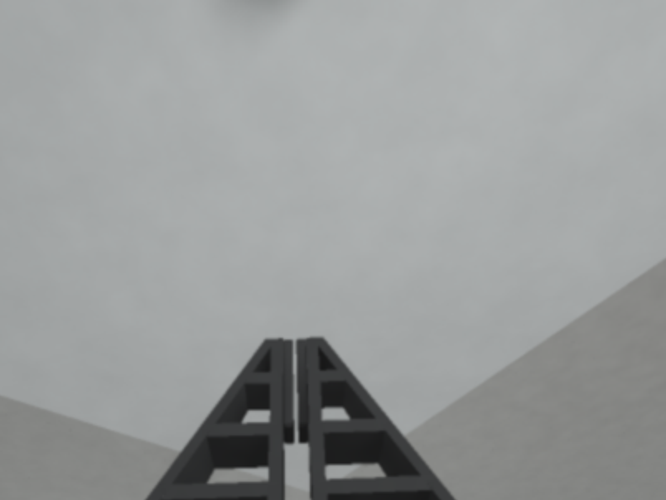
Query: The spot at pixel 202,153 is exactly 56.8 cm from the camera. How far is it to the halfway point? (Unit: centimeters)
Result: 28.4
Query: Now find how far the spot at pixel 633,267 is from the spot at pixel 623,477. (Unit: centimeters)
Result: 256.8
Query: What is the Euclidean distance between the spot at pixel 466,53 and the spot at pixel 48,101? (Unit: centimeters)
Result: 38
